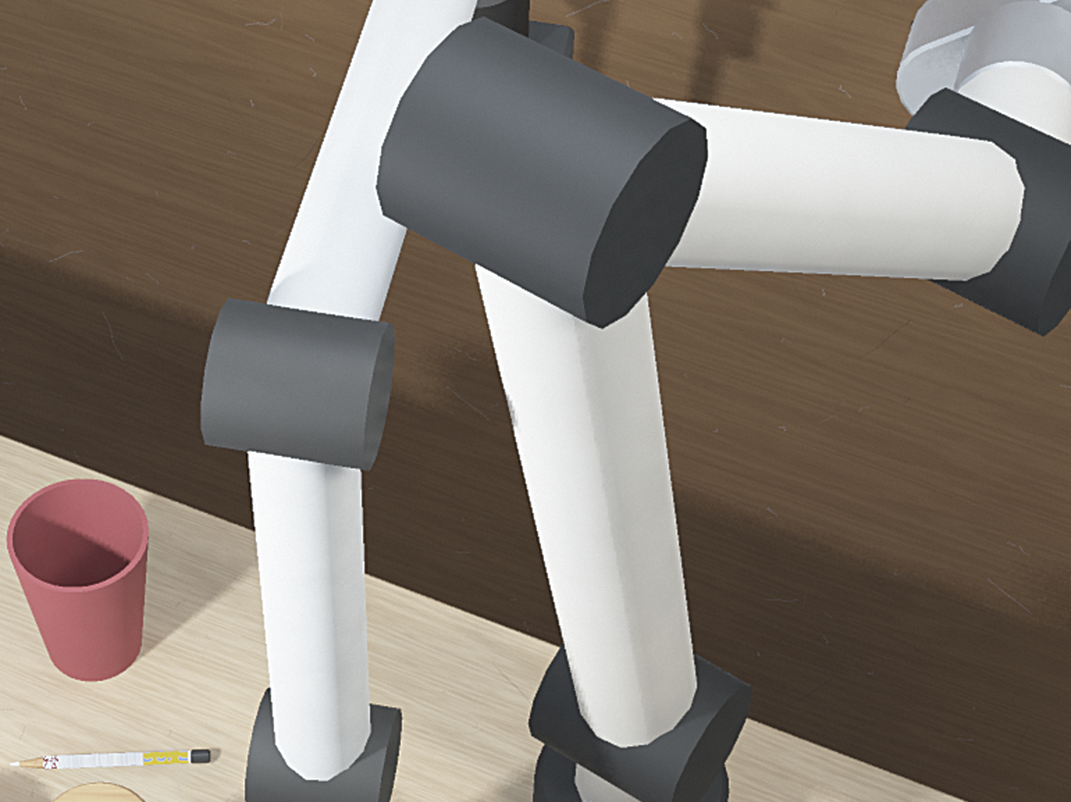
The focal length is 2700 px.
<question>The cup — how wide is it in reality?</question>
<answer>That'd be about 0.06 metres.</answer>
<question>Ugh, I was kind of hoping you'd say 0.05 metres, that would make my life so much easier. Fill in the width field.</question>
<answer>Something like 0.06 metres.</answer>
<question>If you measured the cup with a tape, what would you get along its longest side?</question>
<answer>0.11 metres, roughly.</answer>
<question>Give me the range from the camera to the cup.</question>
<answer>Its depth is about 1.44 metres.</answer>
